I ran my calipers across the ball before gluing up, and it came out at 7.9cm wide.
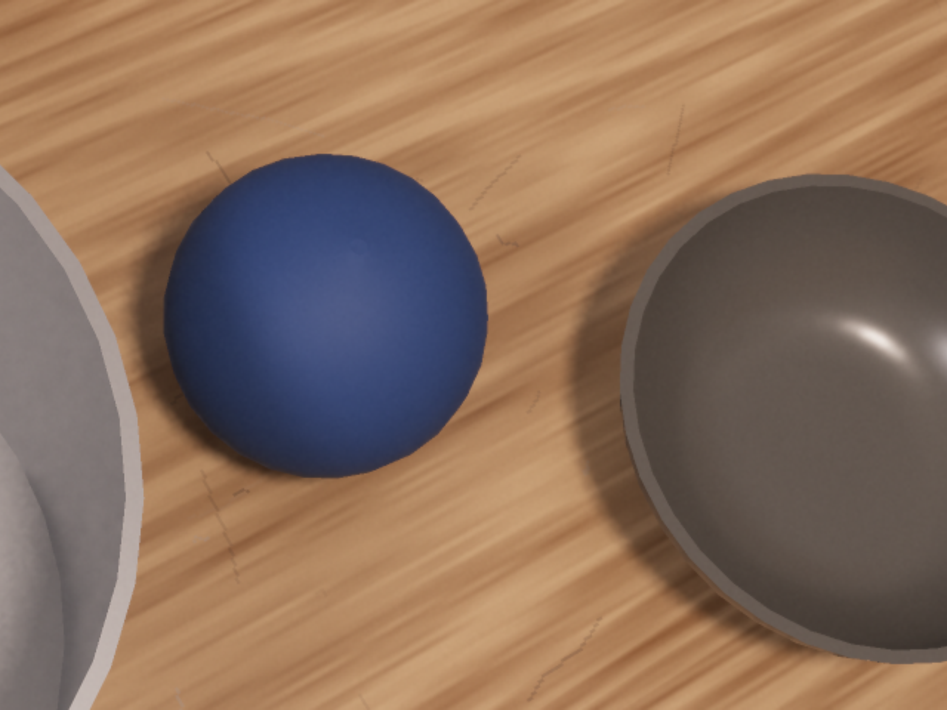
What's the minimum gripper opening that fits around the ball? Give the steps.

Actual span = 7.9 cm (as stated)
There's nothing to calculate: the width is 7.9 cm.
